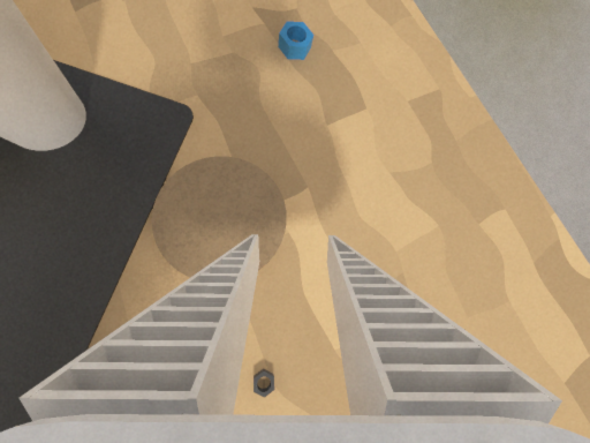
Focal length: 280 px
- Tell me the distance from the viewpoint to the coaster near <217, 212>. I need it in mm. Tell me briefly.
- 195 mm from the camera.
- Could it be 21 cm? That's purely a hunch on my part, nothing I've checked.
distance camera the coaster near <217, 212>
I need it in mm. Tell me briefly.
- About 195 mm.
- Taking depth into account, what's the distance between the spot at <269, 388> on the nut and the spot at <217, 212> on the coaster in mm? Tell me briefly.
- roughly 119 mm
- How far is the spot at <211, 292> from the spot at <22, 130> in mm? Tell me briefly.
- roughly 171 mm
